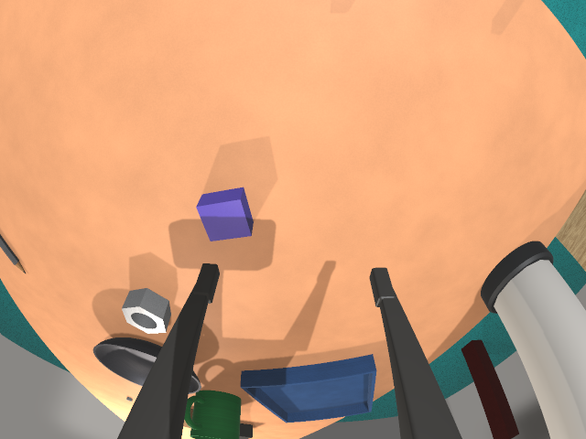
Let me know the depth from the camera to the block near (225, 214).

14.2 centimetres.

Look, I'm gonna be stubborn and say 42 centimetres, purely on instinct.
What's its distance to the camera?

Close to 14.2 centimetres.

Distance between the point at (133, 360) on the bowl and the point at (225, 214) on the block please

About 29.2 centimetres.

